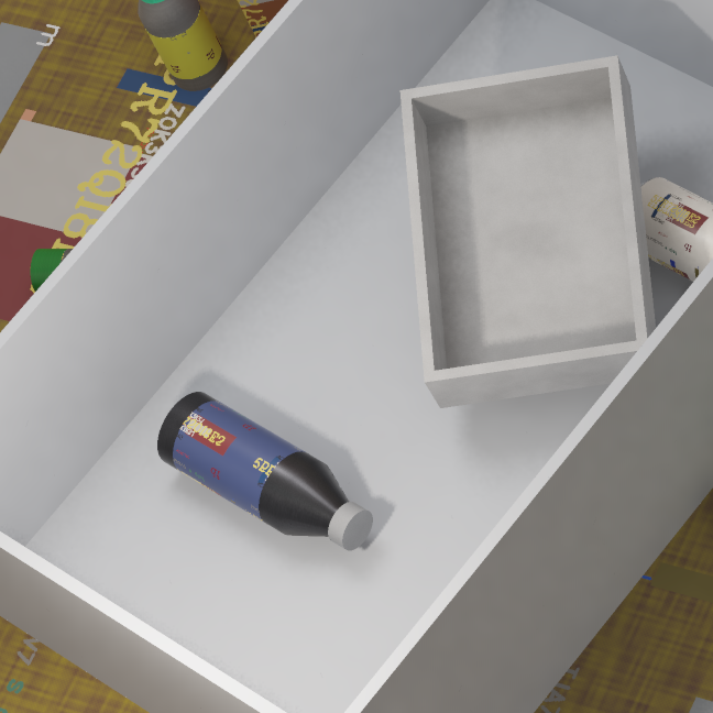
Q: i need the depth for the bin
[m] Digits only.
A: 2.97
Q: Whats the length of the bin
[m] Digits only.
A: 0.22
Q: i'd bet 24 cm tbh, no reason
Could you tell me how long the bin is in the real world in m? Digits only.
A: 0.22
